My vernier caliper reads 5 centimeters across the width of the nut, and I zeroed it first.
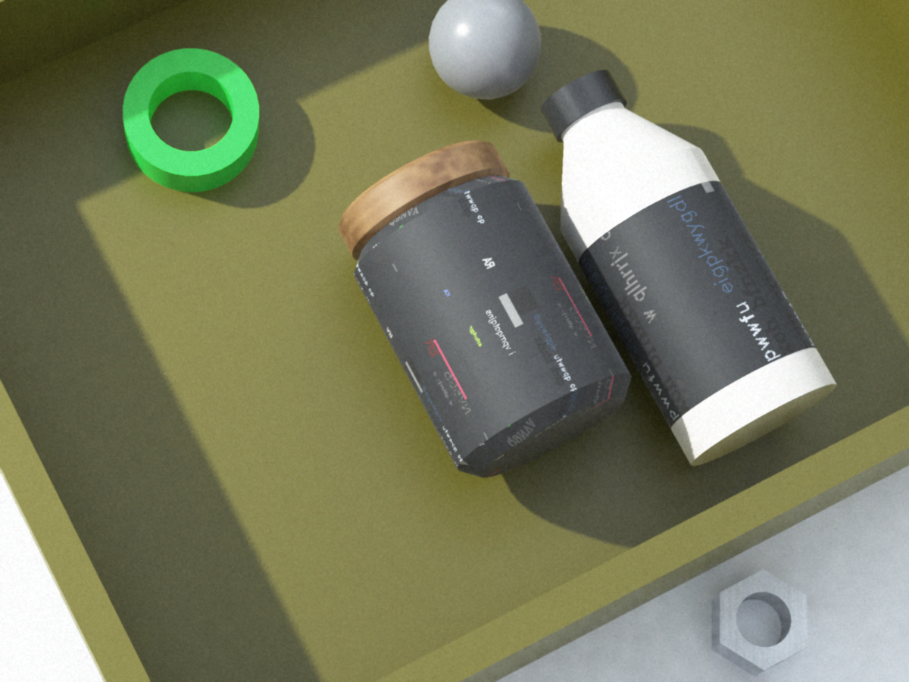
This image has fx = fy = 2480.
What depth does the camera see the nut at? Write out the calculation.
True span = 5.0 cm (given)
Endpoints: (712, 648), (806, 596)
Apparent span = √((806 − 712)² + (648 − 596)²) = 107 px
Depth = focal length × true span / apparent span = 2480 × 5.0 / 107 = 115.9 cm
